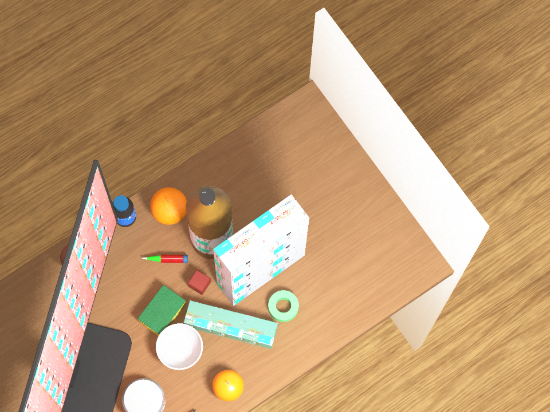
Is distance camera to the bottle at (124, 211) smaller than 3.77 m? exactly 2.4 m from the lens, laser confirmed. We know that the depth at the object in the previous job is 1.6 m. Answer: Yes.
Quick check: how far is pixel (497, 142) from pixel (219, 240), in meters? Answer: 1.08
